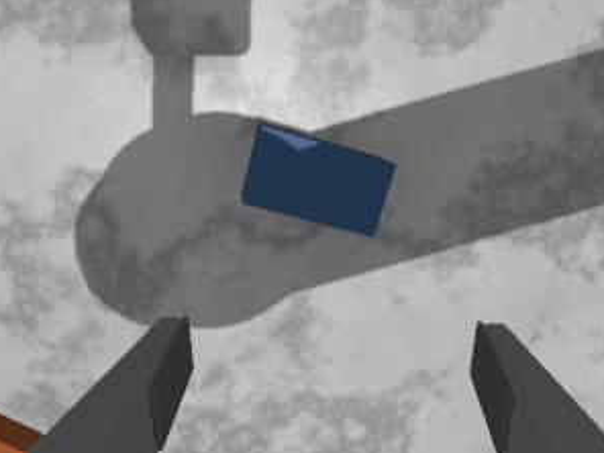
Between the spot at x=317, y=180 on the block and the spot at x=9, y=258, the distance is 6 inches.
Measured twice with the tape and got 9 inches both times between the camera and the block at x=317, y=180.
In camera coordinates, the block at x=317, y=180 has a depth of 9 inches.
